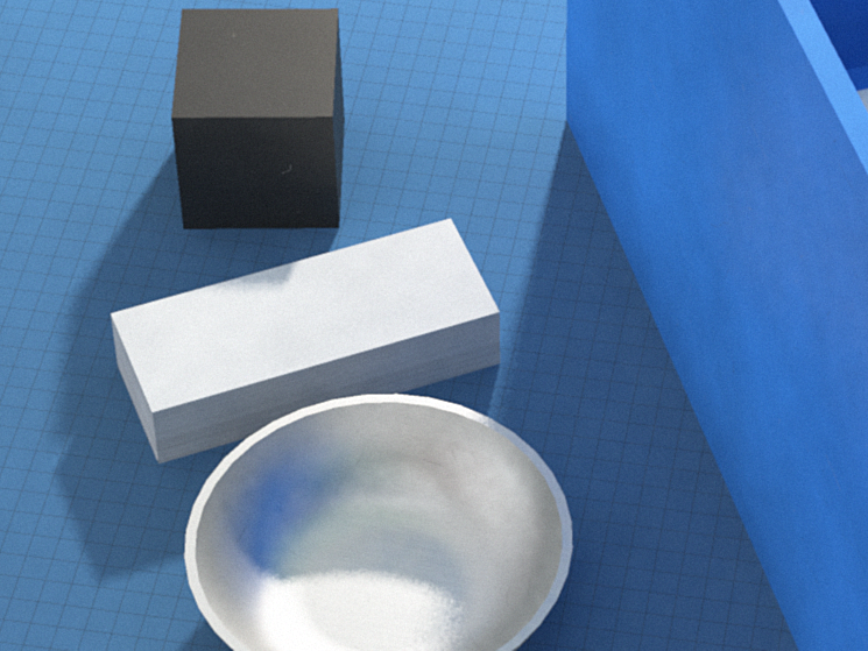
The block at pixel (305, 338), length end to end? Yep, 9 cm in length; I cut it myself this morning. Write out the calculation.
Real span ≈ 9.0 cm, as given
There's nothing to calculate: the length is 9.0 cm.
